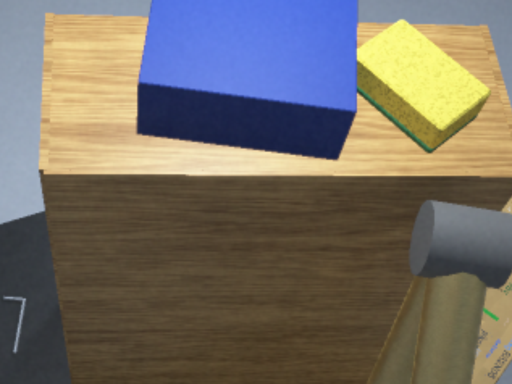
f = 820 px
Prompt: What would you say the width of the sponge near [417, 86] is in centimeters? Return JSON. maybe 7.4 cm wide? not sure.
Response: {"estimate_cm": 7.3}

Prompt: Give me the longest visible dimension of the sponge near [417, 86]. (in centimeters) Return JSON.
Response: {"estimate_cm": 10.7}

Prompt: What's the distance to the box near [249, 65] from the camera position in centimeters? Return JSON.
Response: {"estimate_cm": 62.8}

